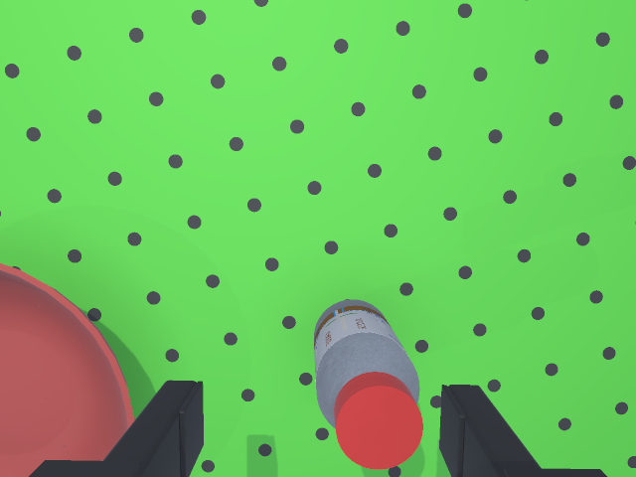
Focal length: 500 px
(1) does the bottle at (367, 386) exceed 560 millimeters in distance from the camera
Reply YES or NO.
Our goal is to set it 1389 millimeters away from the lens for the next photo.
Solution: NO
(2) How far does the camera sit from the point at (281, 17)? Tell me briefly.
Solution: The distance from the camera to the point at (281, 17) is 258 millimeters.
